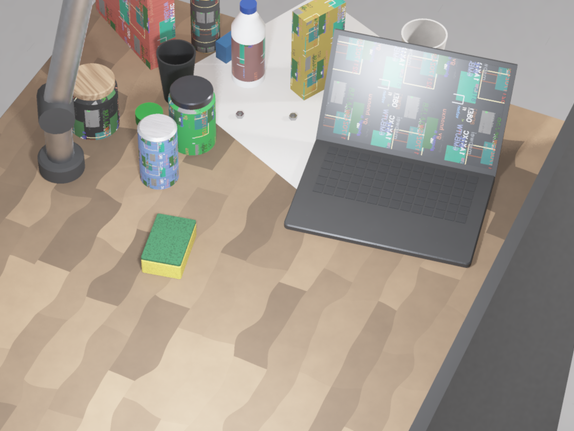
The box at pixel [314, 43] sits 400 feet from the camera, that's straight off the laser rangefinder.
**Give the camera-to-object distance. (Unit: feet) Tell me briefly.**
It looks closer to 10.3 feet, so I'd double-check that 400 feet.

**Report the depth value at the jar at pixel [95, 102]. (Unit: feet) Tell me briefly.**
Roughly 10.1 feet from the viewpoint.

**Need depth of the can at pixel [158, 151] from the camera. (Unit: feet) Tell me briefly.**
It's about 9.9 feet away.

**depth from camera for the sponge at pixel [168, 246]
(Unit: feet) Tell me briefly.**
It's about 9.6 feet away.

